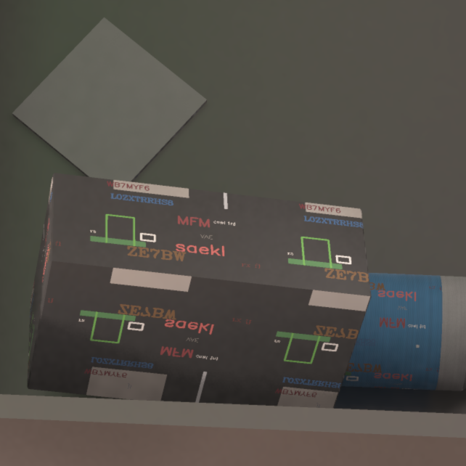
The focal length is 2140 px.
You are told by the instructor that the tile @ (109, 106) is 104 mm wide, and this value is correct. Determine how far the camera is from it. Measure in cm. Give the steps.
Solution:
Physical size = 10.4 cm (your figure)
Edges: (61, 62), (158, 153)
Apparent size = √((158 - 61)² + (153 - 62)²) = 133 px
Distance from the camera = focal length × physical size / apparent size = 2140 × 10.4 / 133 = 167.3 cm
